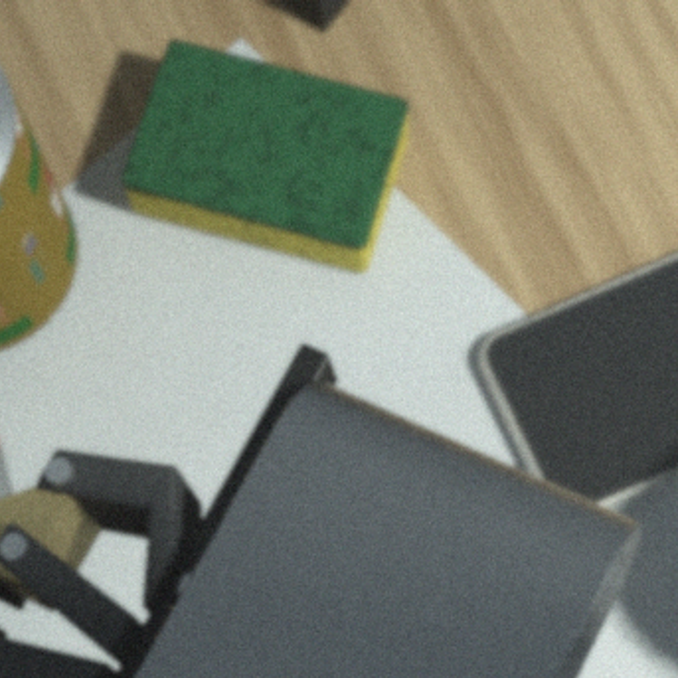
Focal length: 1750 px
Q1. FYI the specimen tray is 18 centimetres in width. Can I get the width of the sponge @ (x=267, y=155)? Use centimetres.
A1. 6 centimetres

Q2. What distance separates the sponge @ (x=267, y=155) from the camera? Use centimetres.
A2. 58.7 centimetres

